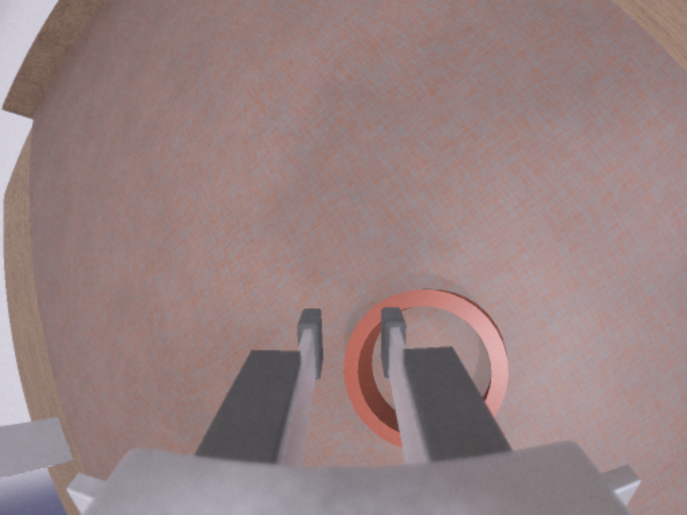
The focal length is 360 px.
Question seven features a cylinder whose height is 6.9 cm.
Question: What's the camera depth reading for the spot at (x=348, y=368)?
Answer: 20.2 cm

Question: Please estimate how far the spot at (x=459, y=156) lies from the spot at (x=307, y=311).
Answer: 14.5 cm

